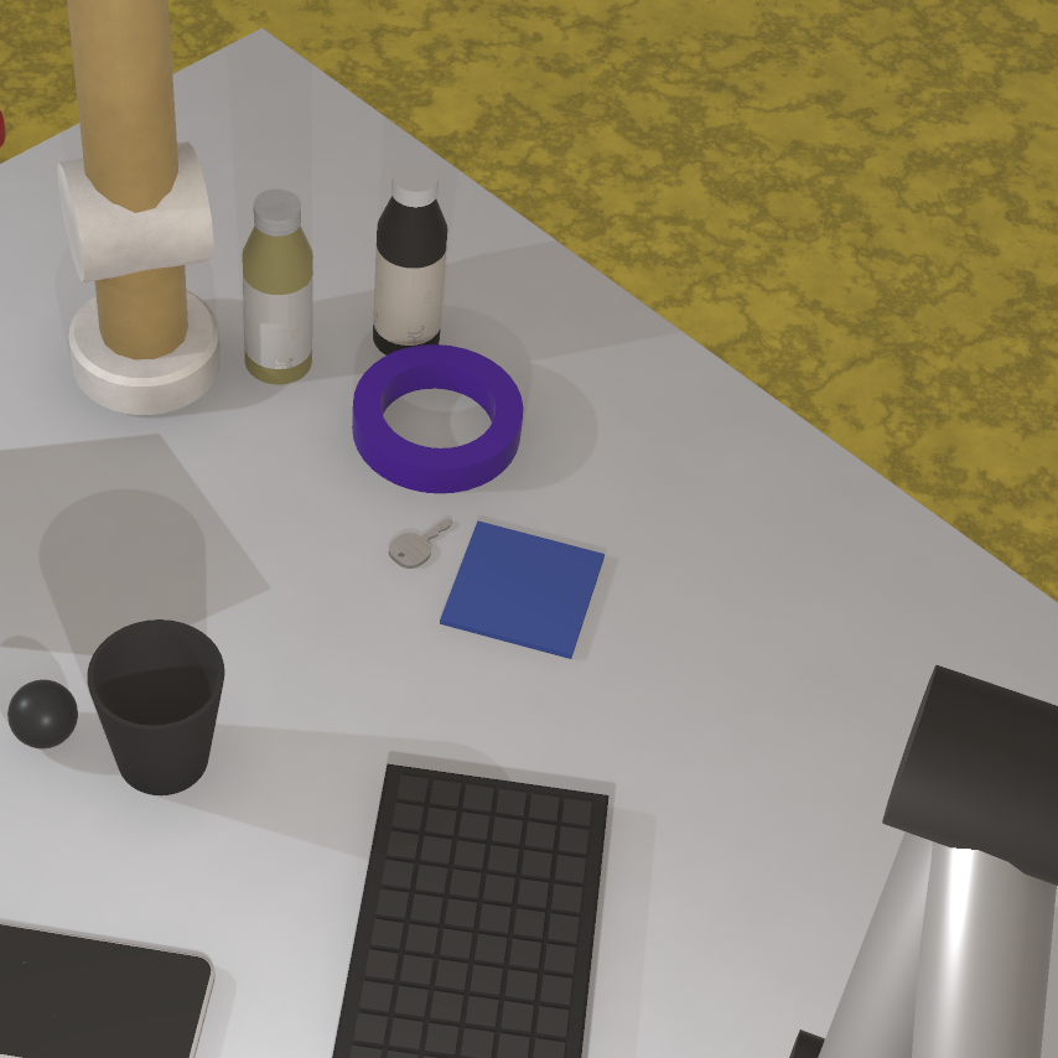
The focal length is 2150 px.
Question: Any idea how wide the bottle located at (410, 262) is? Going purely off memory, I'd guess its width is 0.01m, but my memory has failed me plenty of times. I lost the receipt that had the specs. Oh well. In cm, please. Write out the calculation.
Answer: Distance from the camera ~ 141.3 cm
Edge pixels: (375, 257), (445, 259)
Apparent span = sqrt((445 - 375)**2 + (259 - 257)**2) = 70 px
Physical span = distance from the camera * apparent span / focal length = 141.3 * 70 / 2150 = 4.6 cm
